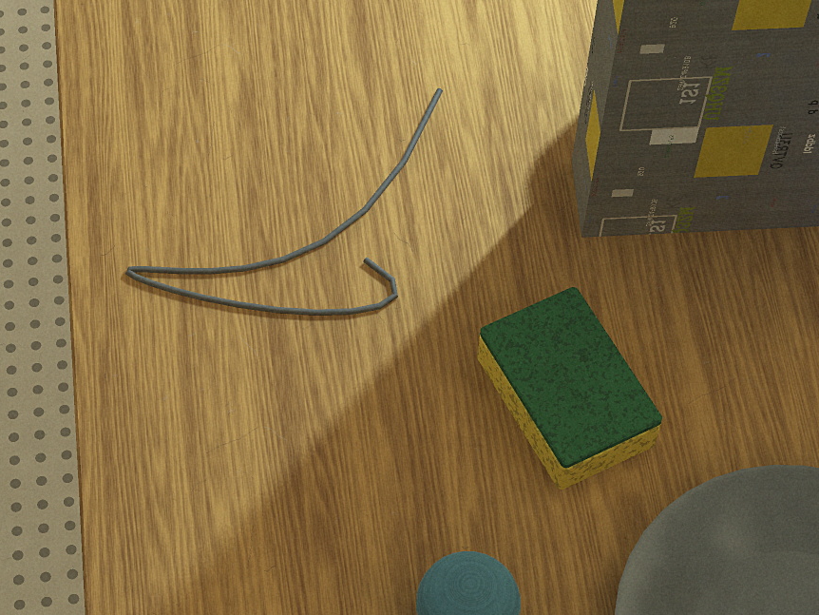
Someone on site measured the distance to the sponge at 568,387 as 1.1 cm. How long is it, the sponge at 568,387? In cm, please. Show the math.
1.1 cm can't be right, so I'll go by the picture.
Depth: about 114.3 cm
Endpoints: (522, 310), (616, 463)
Span in pixels = sqrt((616 - 522)^2 + (463 - 310)^2) = 180 px
Focal length: about 1980 px
Real span = depth * span in pixels / focal length = 114.3 * 180 / 1980 = 10.4 cm
